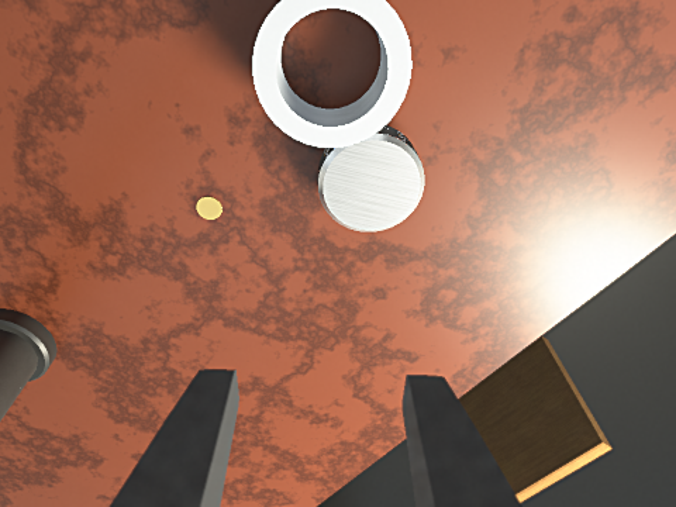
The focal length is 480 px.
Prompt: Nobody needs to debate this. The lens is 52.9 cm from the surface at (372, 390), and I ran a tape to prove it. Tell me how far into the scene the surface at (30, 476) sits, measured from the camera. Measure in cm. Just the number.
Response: 60

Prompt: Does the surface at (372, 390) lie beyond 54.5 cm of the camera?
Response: No

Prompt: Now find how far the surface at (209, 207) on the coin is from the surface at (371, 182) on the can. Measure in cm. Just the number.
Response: 14.2

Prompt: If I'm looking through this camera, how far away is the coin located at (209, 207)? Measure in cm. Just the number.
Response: 40.7

